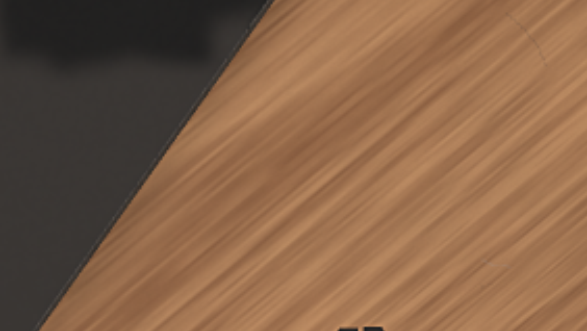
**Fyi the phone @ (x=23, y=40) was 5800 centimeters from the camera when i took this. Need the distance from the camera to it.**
It looks closer to 19.1 centimeters, so I'd double-check that 5800 centimeters.

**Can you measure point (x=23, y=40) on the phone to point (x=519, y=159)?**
14.1 centimeters.

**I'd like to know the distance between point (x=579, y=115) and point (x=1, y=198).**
16.1 centimeters.

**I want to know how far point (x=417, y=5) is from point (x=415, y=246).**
7.4 centimeters.

